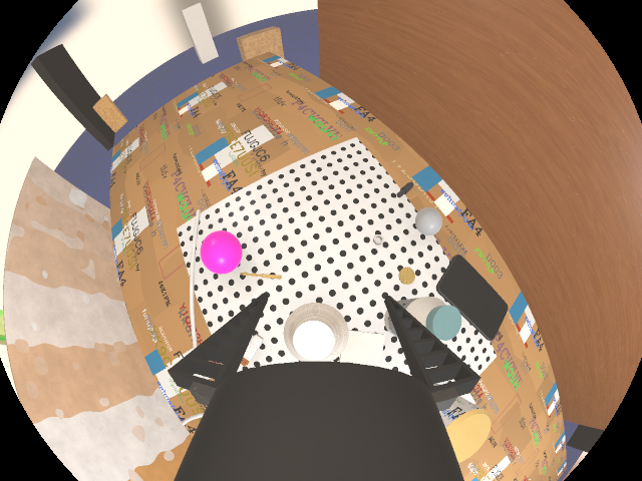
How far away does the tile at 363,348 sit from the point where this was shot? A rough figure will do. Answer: Approximately 24 cm.
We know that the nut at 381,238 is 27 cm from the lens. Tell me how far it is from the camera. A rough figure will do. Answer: Based on your figure, 27 cm.
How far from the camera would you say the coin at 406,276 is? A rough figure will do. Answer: The depth is 26 cm.
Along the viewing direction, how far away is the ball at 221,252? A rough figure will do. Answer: 22 cm.
